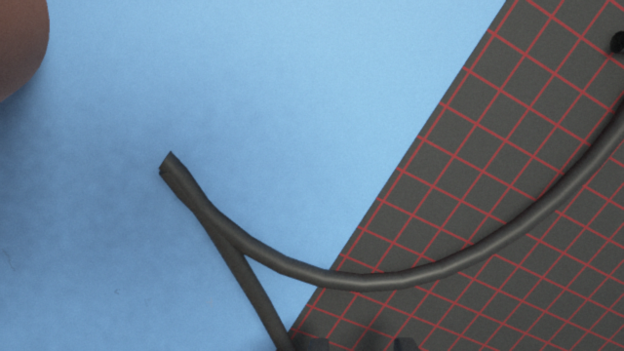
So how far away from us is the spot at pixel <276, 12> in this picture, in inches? 4.9
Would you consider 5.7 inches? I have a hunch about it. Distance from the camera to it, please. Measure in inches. 4.9
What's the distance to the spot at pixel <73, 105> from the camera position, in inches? 5.1
